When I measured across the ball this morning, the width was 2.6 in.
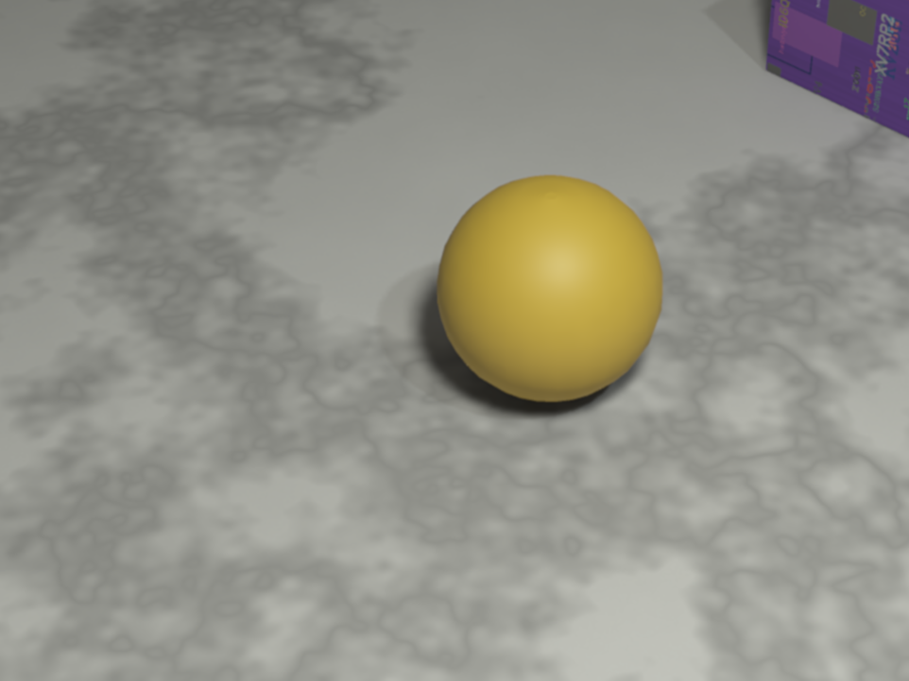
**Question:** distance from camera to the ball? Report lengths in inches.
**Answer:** 21.8 in

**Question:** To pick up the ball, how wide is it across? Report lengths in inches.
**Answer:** 2.6 in

